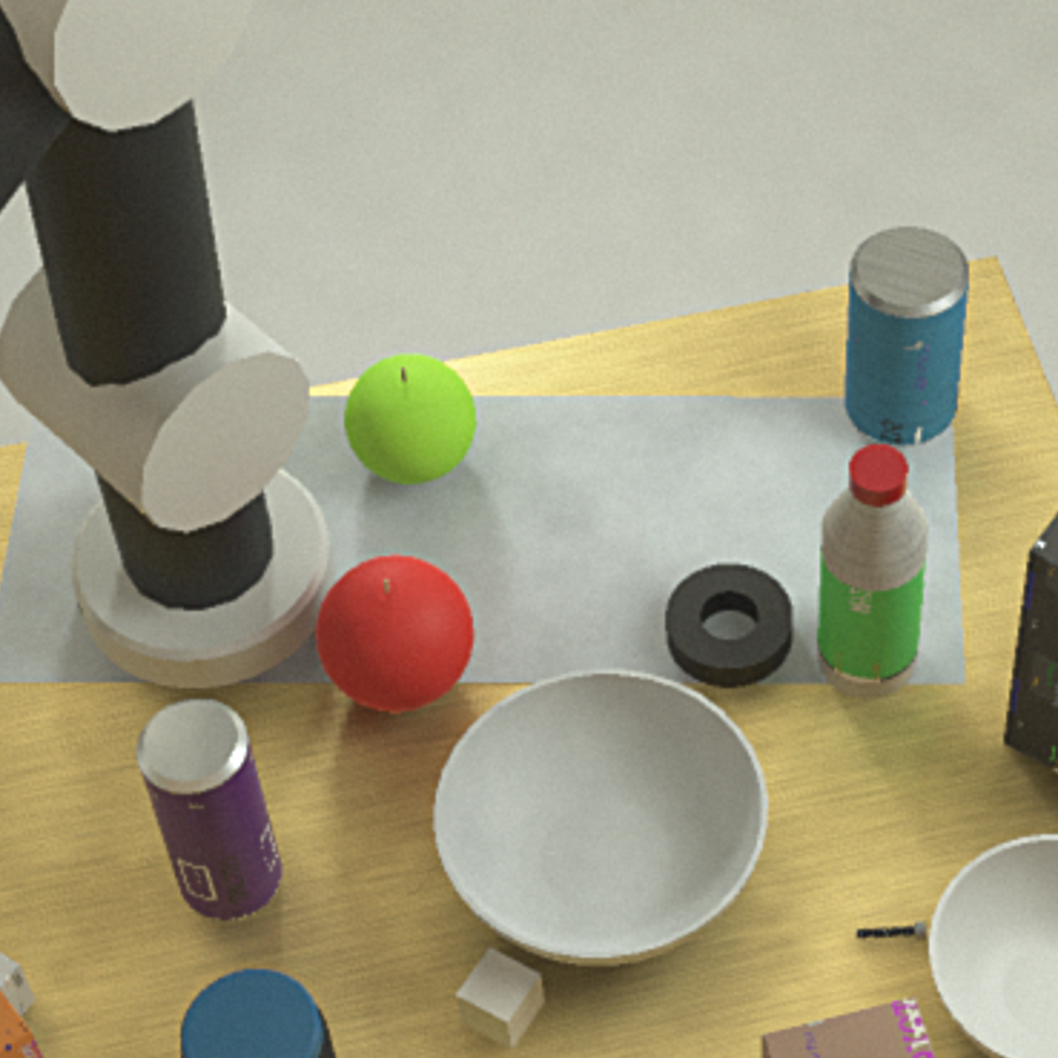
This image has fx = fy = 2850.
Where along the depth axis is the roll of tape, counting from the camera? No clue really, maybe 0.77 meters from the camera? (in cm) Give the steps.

Real size ≈ 6.8 cm
Opposite edges: (666, 625), (792, 625)
Size in pixels = 792 − 666 = 126 px
Depth = focal length × real size / size in pixels = 2850 × 6.8 / 126 = 153.8 cm
